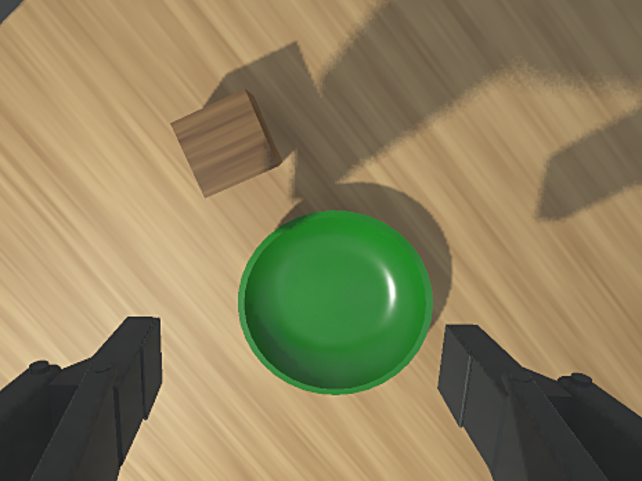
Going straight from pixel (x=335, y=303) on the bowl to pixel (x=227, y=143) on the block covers 9 centimeters.
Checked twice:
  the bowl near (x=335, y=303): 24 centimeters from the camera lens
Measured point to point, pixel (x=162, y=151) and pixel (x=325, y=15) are 10 centimeters apart.
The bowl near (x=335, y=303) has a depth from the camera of 24 centimeters.
